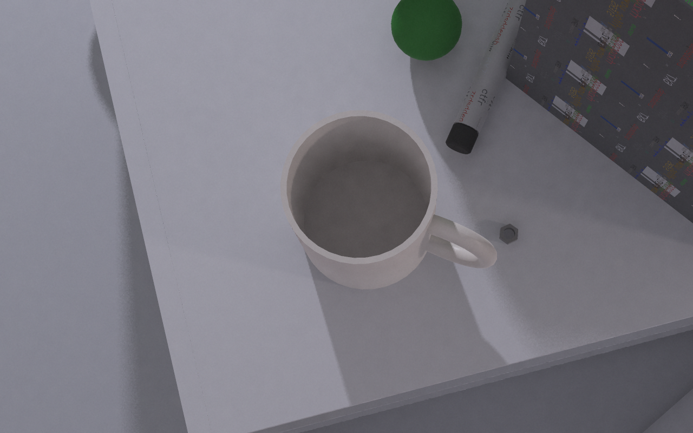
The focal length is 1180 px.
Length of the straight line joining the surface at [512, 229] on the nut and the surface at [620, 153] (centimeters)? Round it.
around 7 centimeters
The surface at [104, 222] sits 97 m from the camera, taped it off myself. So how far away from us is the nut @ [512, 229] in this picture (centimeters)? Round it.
around 66 centimeters
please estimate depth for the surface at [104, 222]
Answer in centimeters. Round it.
Roughly 97 centimeters. The 97 m figure must have the wrong number or unit.
